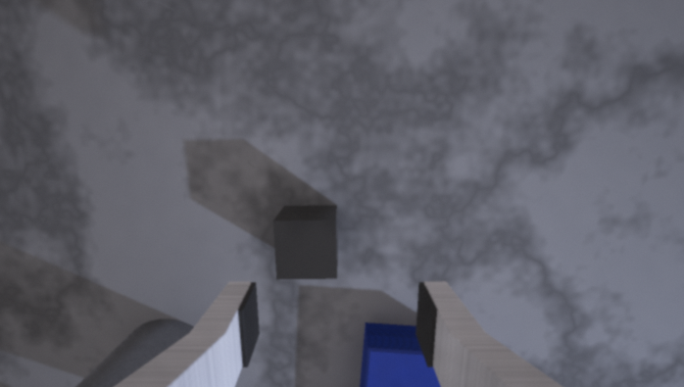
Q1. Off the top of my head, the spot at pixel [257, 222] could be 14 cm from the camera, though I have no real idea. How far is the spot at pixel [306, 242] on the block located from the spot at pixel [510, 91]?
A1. 15.2 cm.

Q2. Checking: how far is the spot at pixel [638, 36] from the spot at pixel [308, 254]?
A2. 23 cm.

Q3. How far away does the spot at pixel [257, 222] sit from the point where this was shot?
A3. 21.7 cm.

